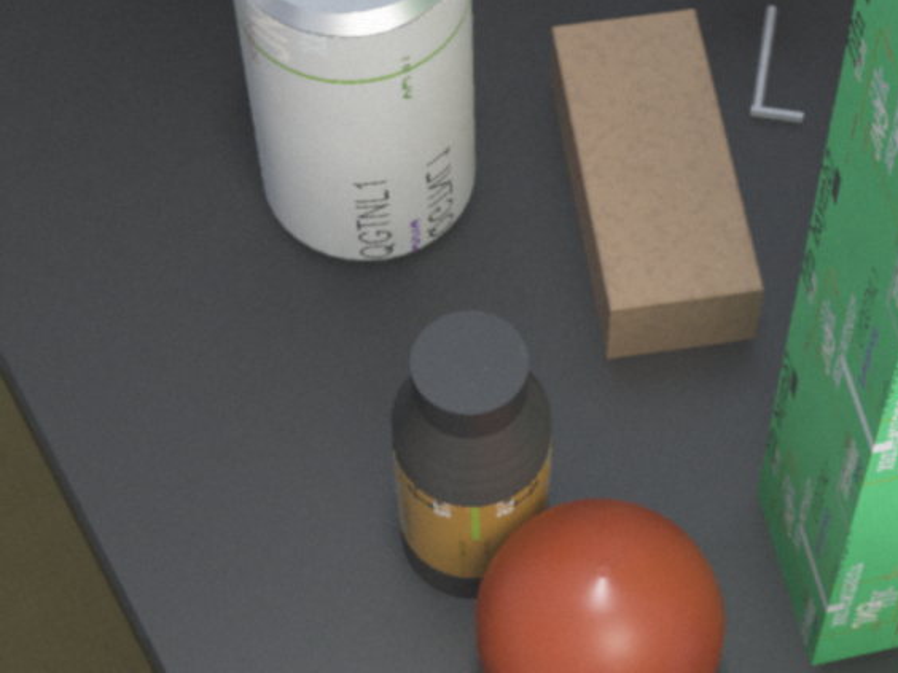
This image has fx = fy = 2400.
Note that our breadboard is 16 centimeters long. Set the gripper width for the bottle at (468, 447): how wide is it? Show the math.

Distance from the camera ≈ 62.7 cm
Opposite edges: (394, 455), (550, 455)
Size in pixels = 550 − 394 = 156 px
Real size = distance from the camera × size in pixels ÷ focal length = 62.7 × 156 ÷ 2400 = 4.1 cm
